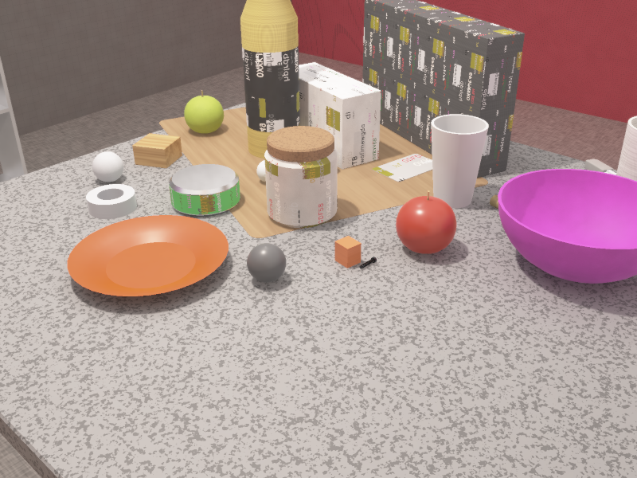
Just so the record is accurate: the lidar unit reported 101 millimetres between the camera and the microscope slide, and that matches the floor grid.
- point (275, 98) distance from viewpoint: 944 millimetres
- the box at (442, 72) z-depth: 928 millimetres
